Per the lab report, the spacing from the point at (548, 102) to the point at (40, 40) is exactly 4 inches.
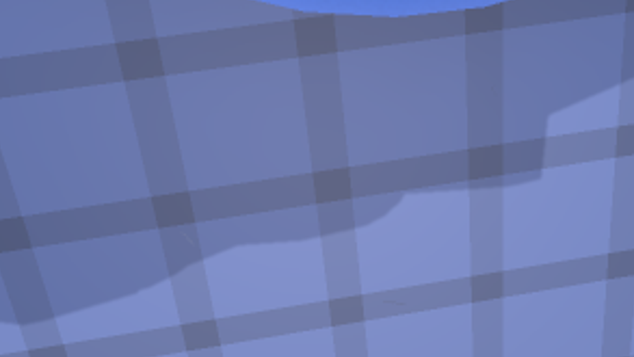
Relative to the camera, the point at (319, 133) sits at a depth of 8 inches.
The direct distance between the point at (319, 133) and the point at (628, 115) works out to 3 inches.
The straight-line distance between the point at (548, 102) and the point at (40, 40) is 4 inches.
